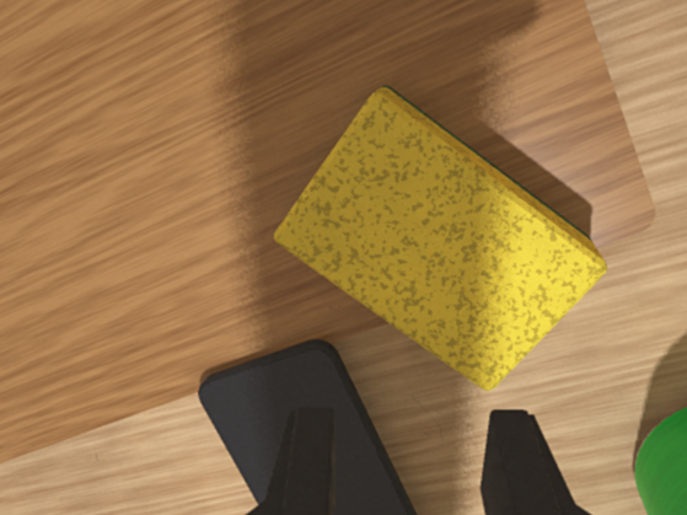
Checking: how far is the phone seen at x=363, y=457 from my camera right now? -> 30.5 cm
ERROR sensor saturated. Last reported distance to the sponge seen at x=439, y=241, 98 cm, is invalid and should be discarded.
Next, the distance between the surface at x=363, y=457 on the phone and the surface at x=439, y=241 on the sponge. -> 12.3 cm
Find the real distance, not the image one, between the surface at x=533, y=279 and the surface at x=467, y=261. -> 2.5 cm
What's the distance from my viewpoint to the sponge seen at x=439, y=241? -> 23.7 cm
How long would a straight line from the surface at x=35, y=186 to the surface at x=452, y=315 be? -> 19.3 cm
